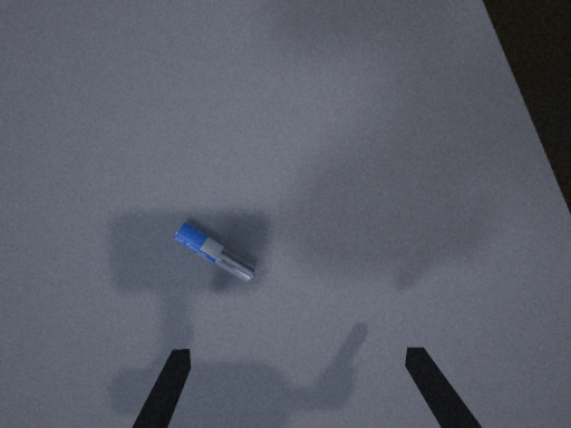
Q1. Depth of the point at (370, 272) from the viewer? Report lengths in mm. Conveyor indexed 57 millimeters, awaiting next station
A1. 160

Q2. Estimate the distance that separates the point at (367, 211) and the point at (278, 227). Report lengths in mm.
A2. 49

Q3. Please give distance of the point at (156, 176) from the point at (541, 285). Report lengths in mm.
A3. 228

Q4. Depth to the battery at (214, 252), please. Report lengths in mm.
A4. 142

